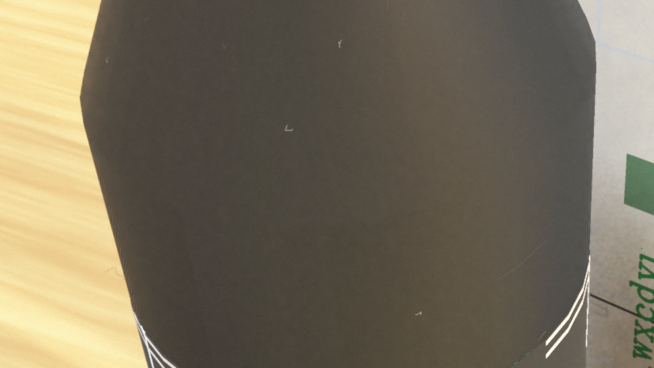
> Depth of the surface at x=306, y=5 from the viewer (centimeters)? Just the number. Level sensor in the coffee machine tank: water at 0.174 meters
16.2
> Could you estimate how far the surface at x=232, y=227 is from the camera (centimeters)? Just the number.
17.3
